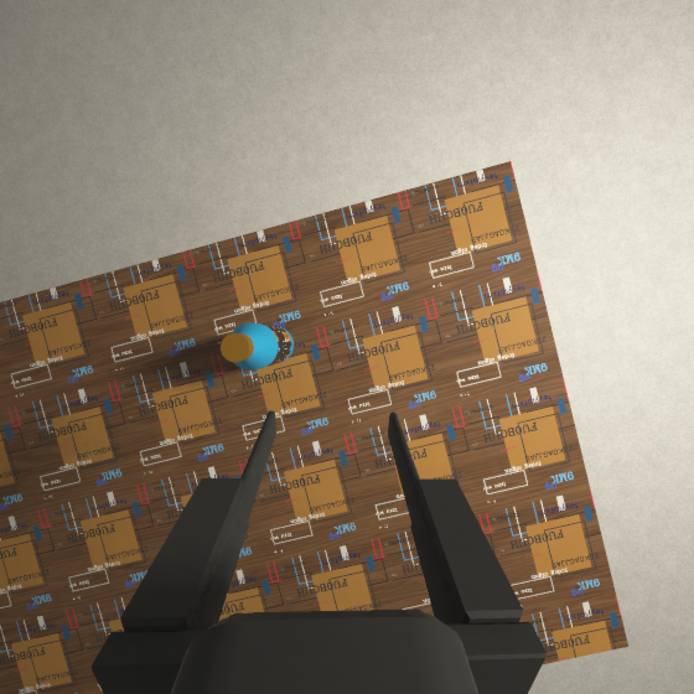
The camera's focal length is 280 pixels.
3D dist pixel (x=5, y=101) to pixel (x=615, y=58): 224.2 cm
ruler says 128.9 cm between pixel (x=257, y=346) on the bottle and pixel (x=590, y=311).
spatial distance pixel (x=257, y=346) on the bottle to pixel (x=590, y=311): 128.9 cm
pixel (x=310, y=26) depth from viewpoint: 106.7 cm
